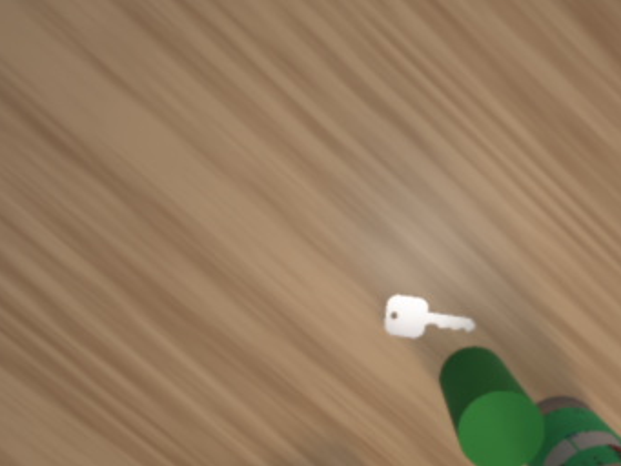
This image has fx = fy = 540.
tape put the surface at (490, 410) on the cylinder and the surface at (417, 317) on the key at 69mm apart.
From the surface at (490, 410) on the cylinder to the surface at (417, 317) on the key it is 69mm.
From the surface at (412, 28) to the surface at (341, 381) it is 173mm.
